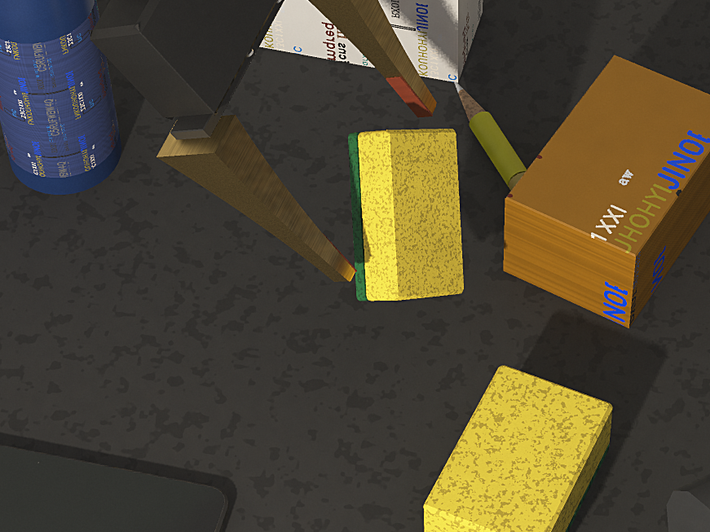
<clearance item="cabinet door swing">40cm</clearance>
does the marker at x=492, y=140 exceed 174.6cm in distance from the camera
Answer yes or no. No.
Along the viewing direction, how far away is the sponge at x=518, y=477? 114.3cm.
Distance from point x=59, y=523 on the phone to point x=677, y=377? 33.5cm.
